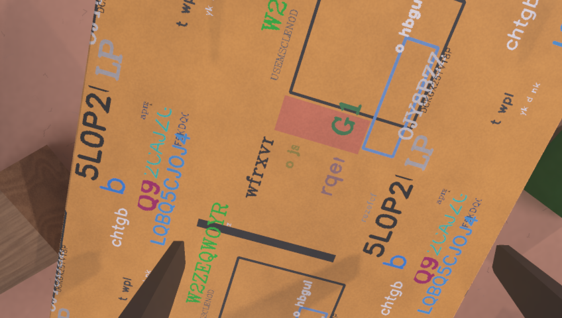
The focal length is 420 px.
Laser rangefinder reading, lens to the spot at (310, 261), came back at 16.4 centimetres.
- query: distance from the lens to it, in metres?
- 0.164 m
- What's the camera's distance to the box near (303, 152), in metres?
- approx. 0.149 m
